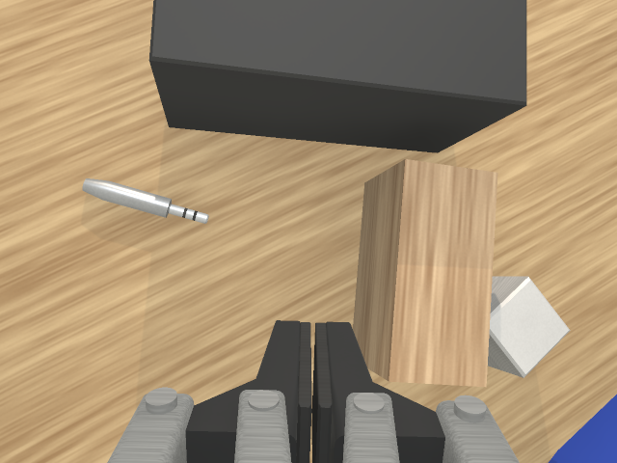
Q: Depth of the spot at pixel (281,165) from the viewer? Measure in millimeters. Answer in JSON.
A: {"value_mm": 183}
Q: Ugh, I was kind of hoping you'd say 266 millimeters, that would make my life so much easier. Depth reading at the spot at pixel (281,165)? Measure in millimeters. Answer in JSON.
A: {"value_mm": 183}
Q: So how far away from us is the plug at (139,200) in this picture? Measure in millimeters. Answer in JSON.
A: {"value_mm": 166}
